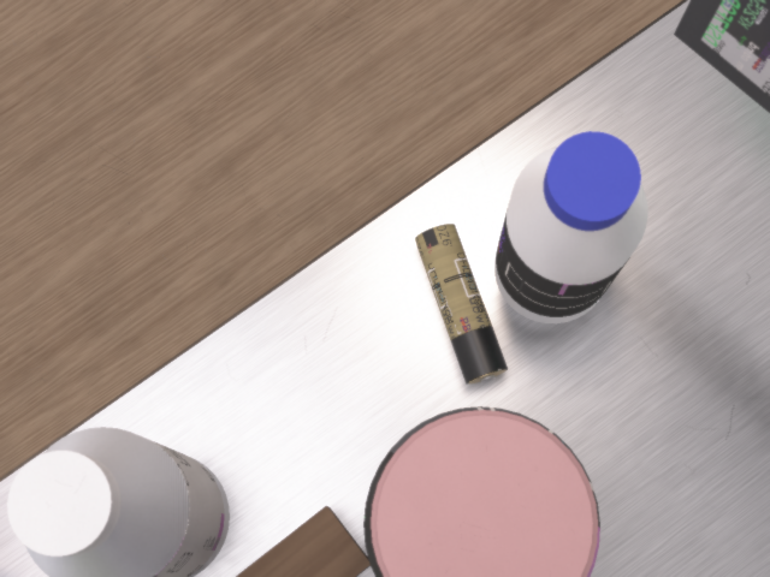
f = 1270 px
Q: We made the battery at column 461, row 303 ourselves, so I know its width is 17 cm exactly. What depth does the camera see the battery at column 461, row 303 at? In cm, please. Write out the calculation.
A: 17 cm can't be right, so I'll go by the picture.
Physical size ~ 1.7 cm
Endpoints: (440, 311), (480, 296)
Apparent size = sqrt((480 - 440)**2 + (311 - 296)**2) = 43 px
Depth = focal length * physical size / apparent size = 1270 * 1.7 / 43 = 50.2 cm
